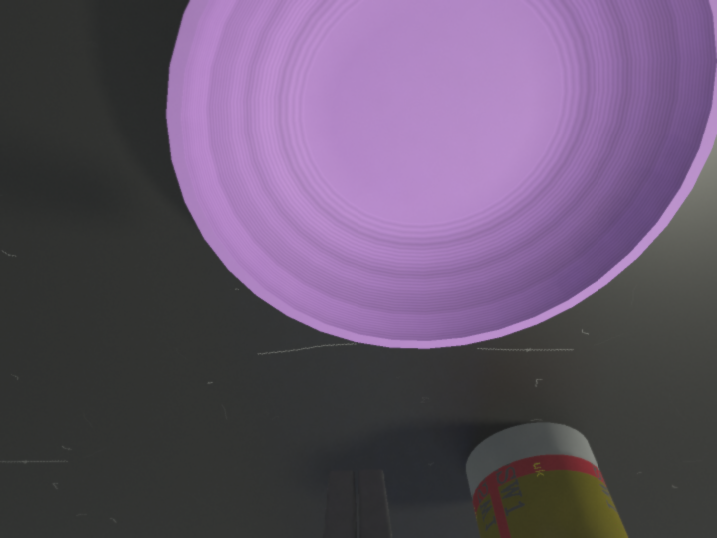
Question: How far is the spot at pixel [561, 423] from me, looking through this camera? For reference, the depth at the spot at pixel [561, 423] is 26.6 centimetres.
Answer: 26.6 centimetres

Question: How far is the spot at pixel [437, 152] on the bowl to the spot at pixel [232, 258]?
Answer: 6.9 centimetres

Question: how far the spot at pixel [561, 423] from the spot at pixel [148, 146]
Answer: 21 centimetres

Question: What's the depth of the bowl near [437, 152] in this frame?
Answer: 17.5 centimetres

